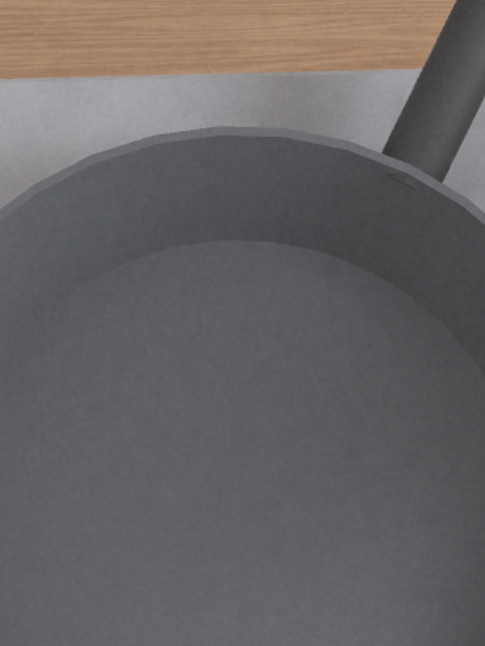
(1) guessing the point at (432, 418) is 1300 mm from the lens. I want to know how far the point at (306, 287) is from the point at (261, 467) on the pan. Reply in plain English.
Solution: roughly 62 mm
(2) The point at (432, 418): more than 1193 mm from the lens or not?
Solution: No.
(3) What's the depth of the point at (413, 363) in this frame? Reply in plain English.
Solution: It's about 1031 mm away.
